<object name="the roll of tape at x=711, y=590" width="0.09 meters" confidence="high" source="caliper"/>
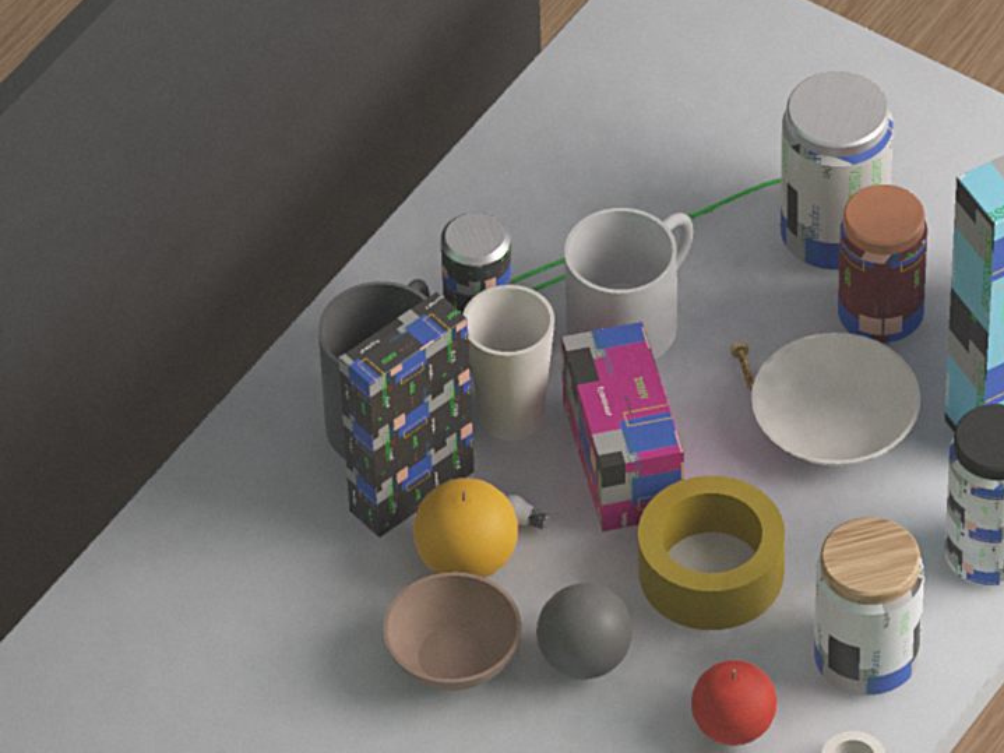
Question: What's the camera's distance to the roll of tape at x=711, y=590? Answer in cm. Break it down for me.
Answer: Actual span = 9.0 cm (from the question)
Edges: (638, 552), (784, 552)
Apparent span = 784 - 638 = 146 px
Focal length ≈ 6140 px
Distance = focal length * actual span / apparent span = 6140 * 9.0 / 146 = 378.5 cm
